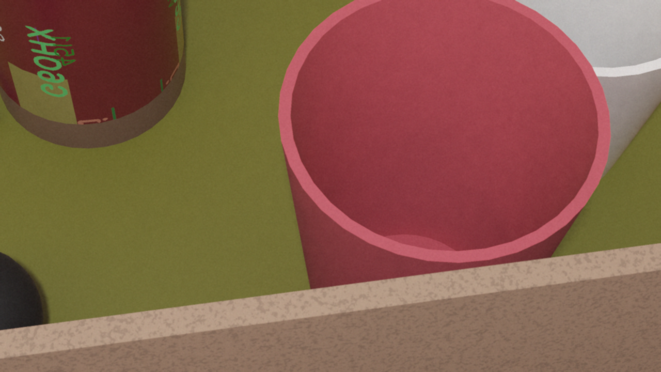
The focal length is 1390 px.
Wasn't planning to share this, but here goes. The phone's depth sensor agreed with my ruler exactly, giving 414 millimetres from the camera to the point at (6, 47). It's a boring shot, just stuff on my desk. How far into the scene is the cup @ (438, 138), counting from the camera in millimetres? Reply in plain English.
It's 397 millimetres away.
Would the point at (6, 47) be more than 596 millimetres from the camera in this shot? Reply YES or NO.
NO
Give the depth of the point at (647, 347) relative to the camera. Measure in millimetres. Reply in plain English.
Depth: 284 millimetres.
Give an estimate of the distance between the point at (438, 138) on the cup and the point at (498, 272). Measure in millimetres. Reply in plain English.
Straight line: 150 millimetres.
